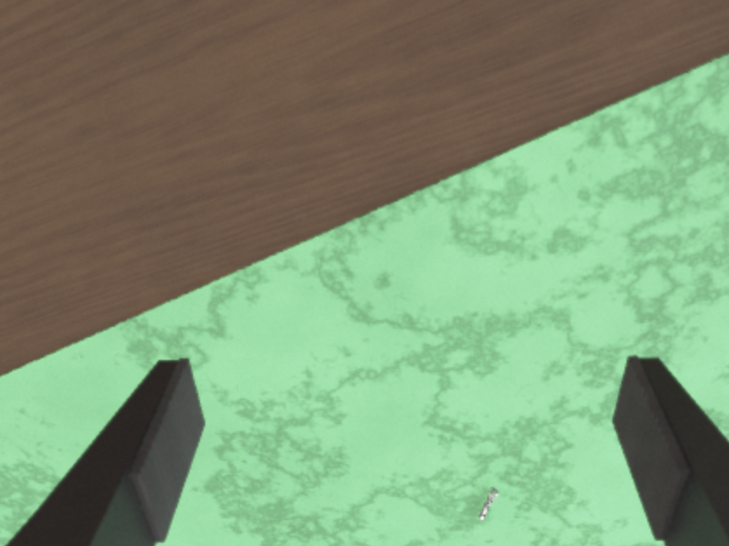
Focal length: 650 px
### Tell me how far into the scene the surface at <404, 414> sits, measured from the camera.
27.2 cm

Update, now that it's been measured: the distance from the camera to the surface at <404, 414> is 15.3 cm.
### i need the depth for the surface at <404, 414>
15.3 cm

